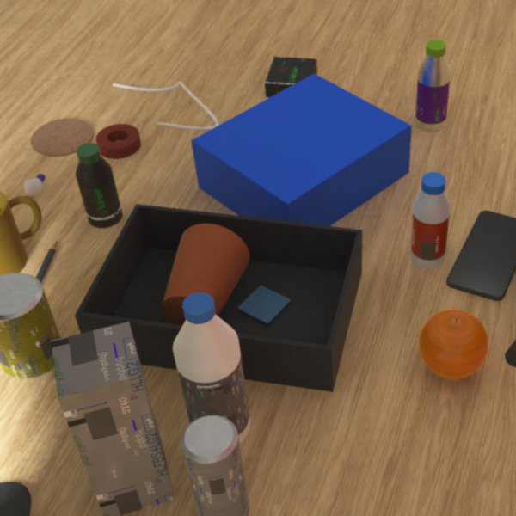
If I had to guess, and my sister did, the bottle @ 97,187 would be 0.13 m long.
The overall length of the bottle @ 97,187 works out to 0.123 m.
